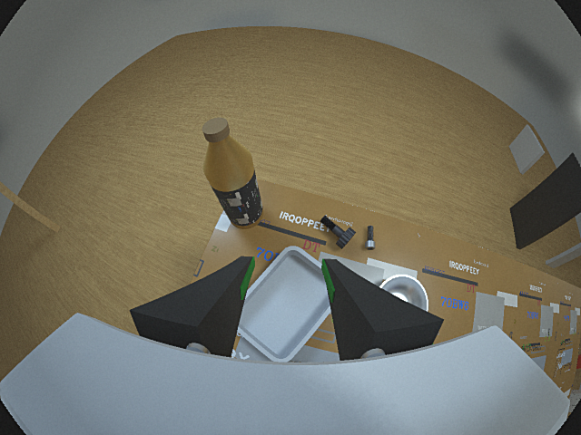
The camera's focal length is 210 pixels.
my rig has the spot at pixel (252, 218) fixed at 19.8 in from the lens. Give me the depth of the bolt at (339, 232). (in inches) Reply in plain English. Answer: The camera is separated from the bolt at (339, 232) by 19.4 in.
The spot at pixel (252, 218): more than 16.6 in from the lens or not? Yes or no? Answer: yes
